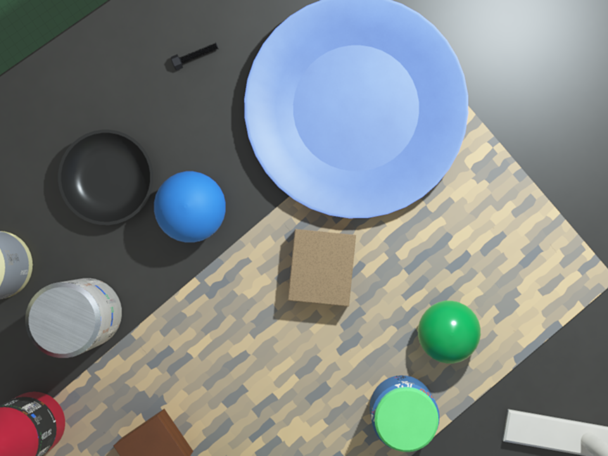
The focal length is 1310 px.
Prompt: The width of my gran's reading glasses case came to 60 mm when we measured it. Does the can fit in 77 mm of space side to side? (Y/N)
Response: Y

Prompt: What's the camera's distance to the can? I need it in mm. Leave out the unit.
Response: 1140

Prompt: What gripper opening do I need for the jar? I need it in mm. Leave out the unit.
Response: 59

